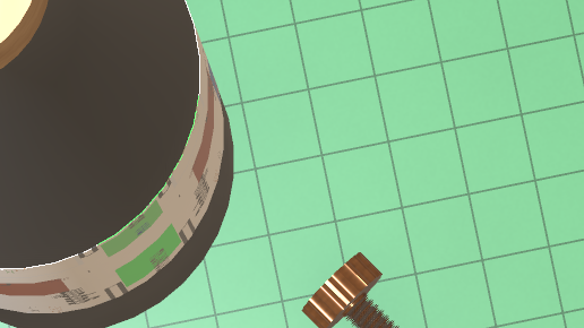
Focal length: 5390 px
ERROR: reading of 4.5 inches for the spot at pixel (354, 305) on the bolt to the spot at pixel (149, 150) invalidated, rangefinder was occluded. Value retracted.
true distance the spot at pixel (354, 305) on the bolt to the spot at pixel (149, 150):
5.4 inches
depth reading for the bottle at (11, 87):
29.4 inches
